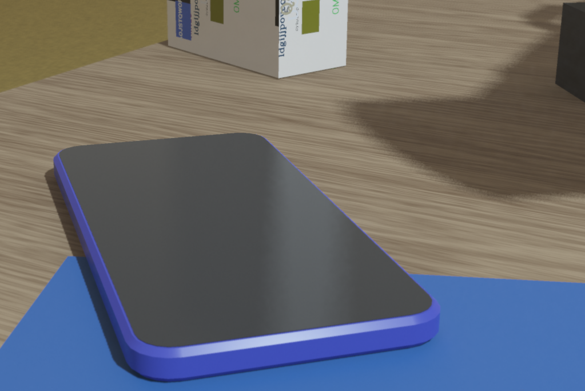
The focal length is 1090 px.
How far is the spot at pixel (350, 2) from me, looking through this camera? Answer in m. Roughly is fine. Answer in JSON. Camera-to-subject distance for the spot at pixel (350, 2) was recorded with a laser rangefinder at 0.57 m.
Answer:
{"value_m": 0.57}
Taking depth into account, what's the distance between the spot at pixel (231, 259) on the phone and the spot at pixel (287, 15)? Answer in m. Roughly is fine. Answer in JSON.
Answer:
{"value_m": 0.19}
